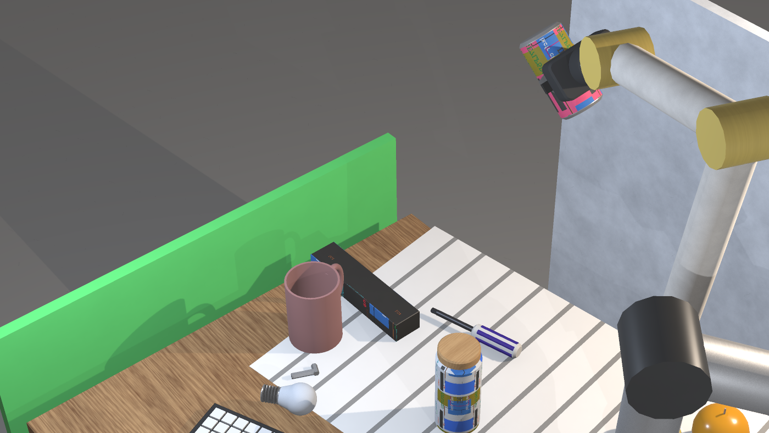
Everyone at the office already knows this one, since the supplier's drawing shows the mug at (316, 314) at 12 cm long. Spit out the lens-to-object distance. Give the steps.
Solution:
Actual size ≈ 12.0 cm (as stated)
Endpoints: (313, 261), (313, 353)
Size in pixels = 353 - 261 = 92 px
Focal length ≈ 1370 px
Depth = focal length · actual size / size in pixels = 1370 · 12.0 / 92 = 178.7 cm
